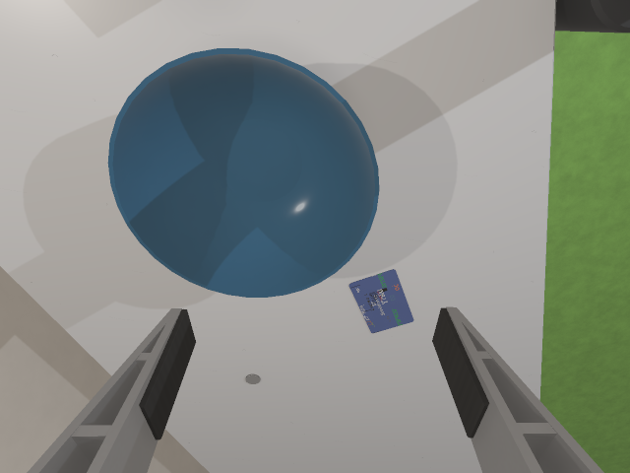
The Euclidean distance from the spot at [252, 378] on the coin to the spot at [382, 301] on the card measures 21.3 cm.
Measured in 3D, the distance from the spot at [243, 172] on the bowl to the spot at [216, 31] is 10.9 cm.
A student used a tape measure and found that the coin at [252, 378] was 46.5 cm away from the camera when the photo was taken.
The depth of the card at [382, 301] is 39.5 cm.
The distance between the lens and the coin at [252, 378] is 46.5 cm.
